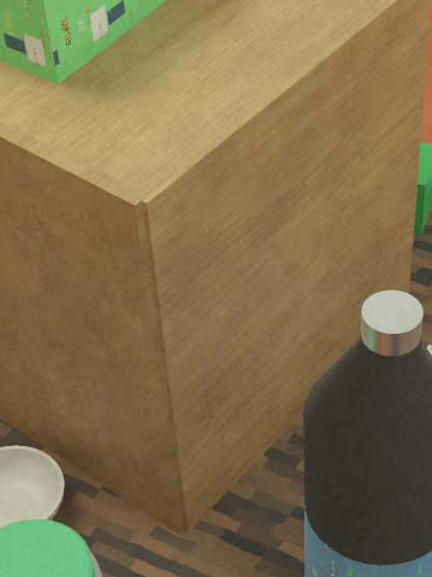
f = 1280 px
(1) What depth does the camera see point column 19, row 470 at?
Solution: 947 millimeters.
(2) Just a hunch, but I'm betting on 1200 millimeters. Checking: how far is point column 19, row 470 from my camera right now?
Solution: 947 millimeters.
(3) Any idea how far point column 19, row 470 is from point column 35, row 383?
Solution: 76 millimeters.
